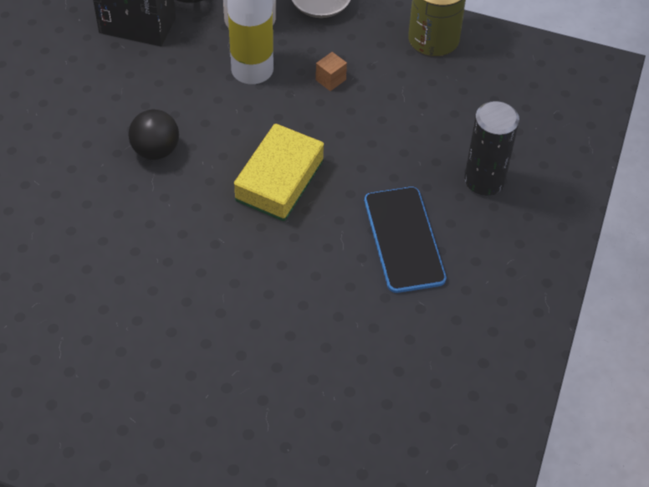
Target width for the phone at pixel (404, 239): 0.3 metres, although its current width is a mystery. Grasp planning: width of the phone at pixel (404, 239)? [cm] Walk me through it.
Depth ≈ 149.4 cm
Edge pixels: (377, 247), (431, 232)
Apparent size = √((431 - 377)² + (247 - 232)²) = 56 px
Focal length ≈ 1190 px
Real size = depth · apparent size / focal length = 149.4 · 56 / 1190 = 7.0 cm
